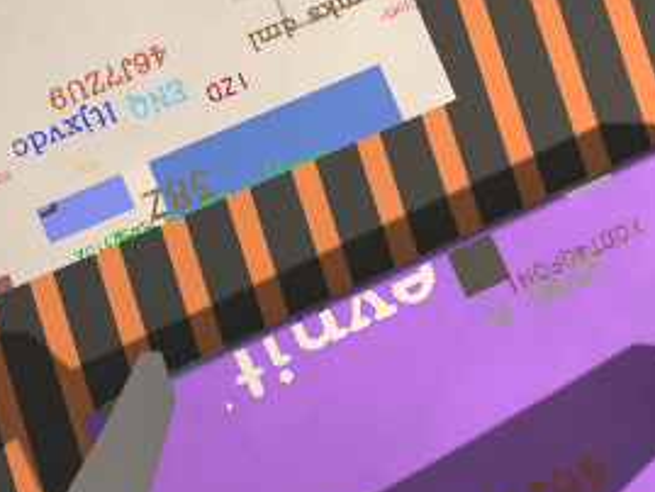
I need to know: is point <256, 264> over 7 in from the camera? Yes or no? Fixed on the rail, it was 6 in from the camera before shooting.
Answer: No.
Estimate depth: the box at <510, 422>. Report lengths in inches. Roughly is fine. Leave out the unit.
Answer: 5
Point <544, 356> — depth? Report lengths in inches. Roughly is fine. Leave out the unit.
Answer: 5
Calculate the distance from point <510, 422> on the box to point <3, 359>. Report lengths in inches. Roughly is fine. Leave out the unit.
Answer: 4
